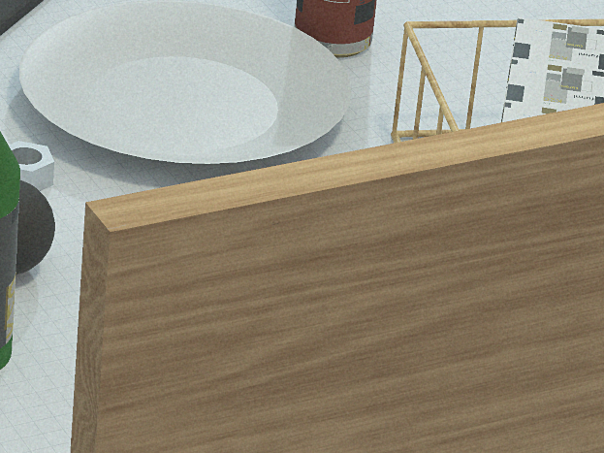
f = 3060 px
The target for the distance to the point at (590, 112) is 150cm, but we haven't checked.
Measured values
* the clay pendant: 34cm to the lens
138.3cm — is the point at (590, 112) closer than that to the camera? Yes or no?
yes
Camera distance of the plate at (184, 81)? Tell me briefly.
Around 198.1cm.
